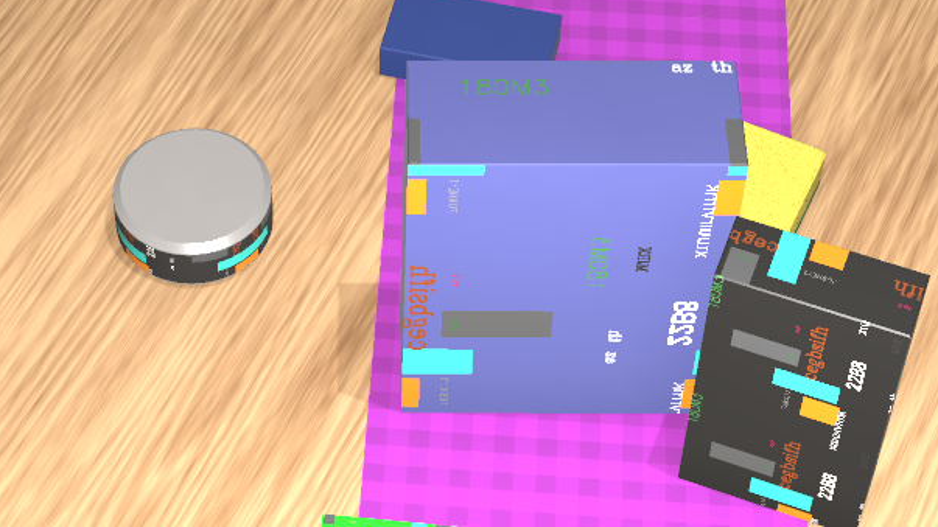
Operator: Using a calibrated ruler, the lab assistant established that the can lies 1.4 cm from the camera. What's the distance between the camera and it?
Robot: That 1.4 cm doesn't fit this picture. I'd estimate 1.4 m.
